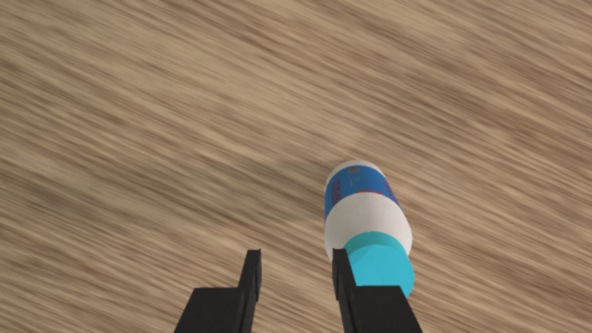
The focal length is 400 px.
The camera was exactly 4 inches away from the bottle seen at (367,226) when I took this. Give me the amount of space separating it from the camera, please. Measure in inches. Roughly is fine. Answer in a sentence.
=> The camera depth at the bottle seen at (367,226) is 4 inches.
